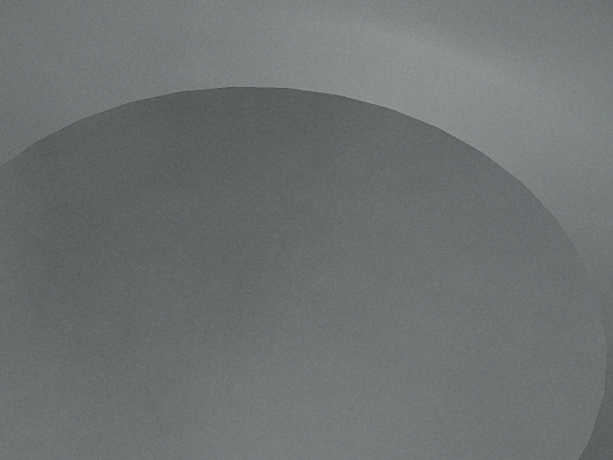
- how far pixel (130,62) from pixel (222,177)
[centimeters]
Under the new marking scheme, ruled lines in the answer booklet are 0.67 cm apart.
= 4.6
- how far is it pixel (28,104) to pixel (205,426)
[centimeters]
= 10.8
